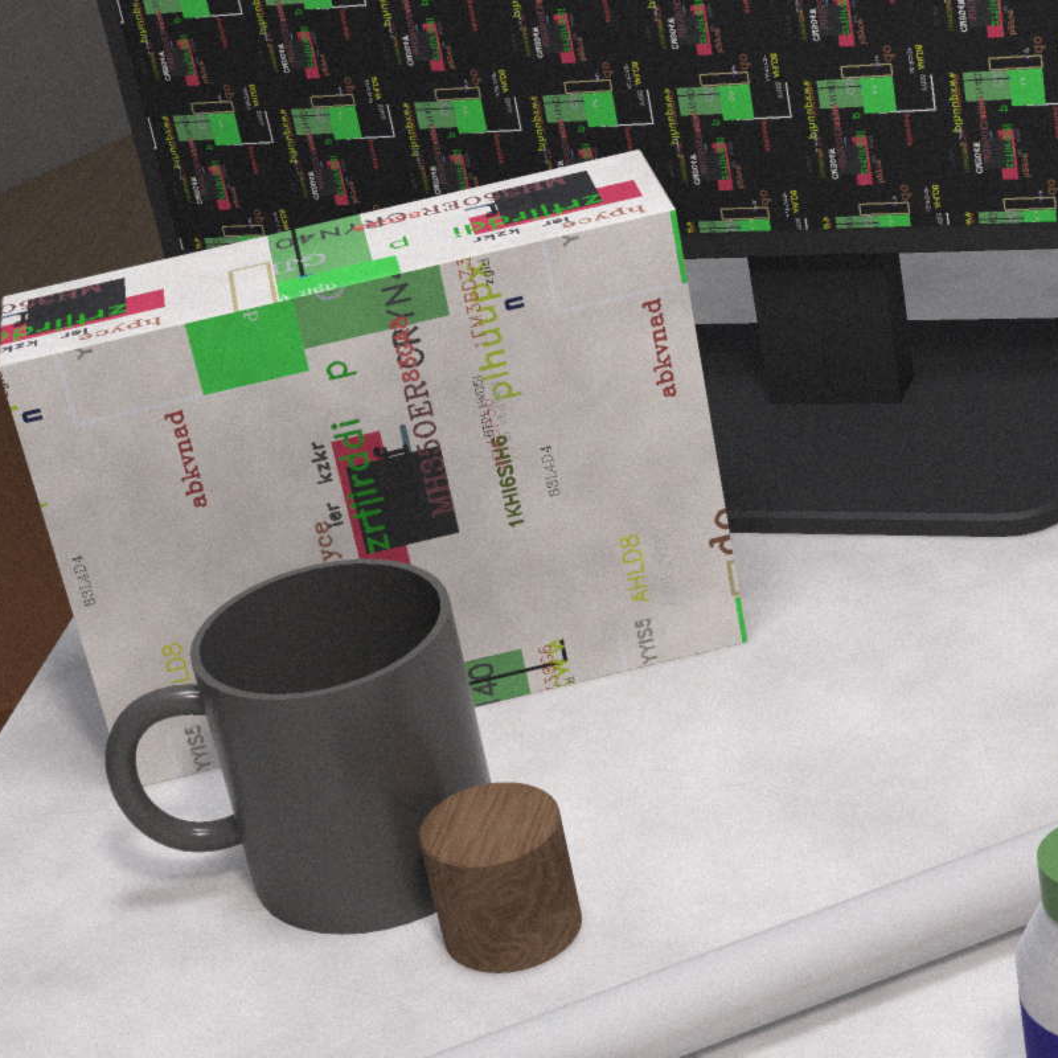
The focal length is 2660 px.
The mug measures 12cm across.
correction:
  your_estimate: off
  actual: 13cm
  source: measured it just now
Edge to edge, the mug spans 13cm.
